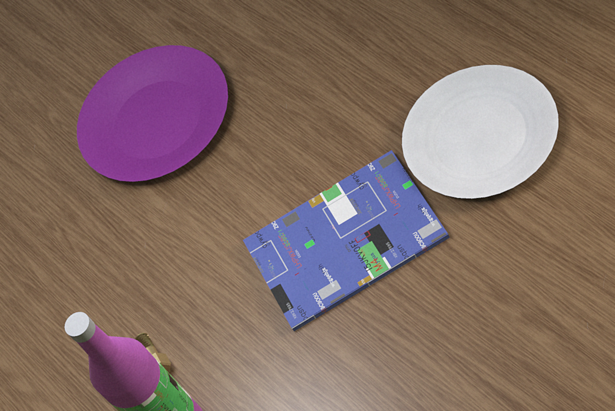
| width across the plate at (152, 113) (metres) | 0.24 |
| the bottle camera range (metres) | 1.69 |
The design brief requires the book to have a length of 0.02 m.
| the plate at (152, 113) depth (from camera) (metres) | 2.15 |
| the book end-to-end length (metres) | 0.24 |
